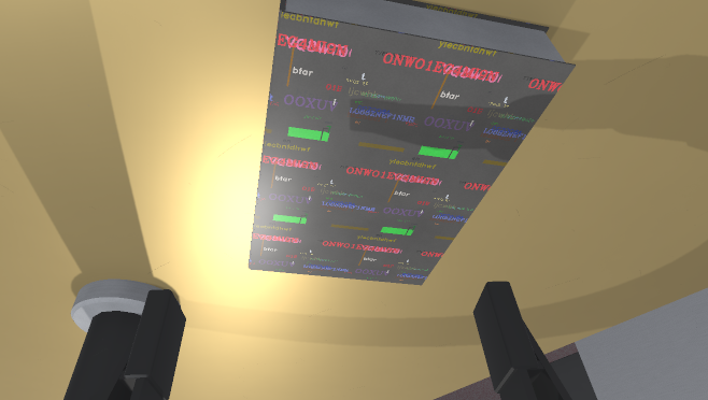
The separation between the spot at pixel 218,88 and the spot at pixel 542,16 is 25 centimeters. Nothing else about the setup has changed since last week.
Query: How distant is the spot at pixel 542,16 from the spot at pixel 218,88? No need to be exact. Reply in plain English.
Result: As the crow flies, the spot at pixel 218,88 to the spot at pixel 542,16 is 25 centimeters.
